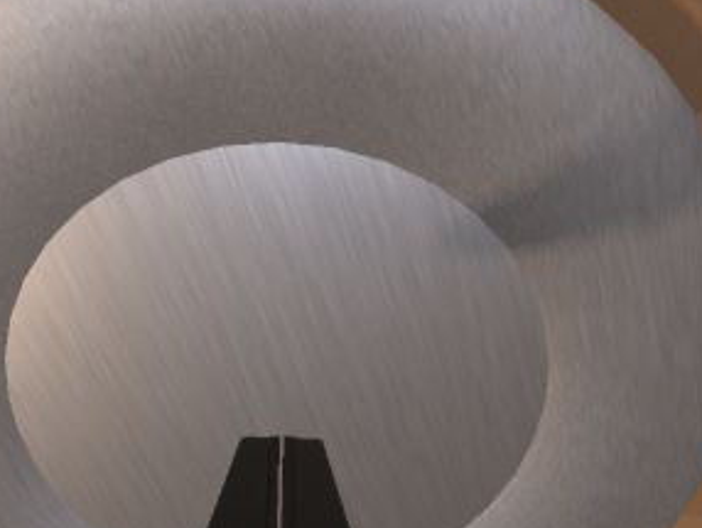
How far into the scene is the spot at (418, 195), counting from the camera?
168 mm

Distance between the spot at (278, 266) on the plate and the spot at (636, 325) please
82 mm

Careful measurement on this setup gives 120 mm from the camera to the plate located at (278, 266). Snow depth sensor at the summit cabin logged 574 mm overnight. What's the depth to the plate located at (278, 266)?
120 mm

